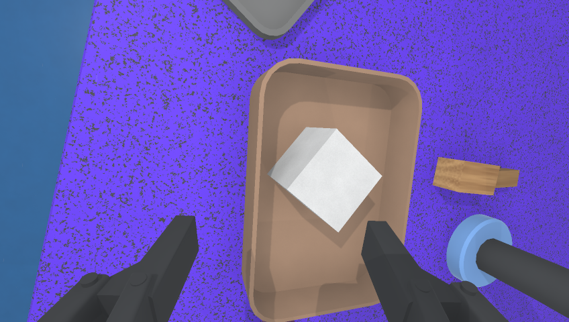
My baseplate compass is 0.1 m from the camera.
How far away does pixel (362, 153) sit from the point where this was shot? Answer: Approximately 0.256 m.
